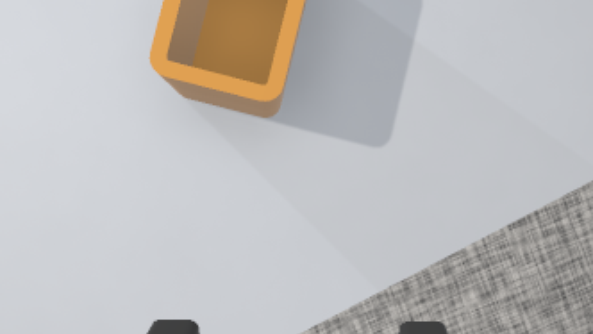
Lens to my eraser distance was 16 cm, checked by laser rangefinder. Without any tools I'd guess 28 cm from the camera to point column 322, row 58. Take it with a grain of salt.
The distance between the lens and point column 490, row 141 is 38.8 cm.
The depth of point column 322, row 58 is 38.5 cm.
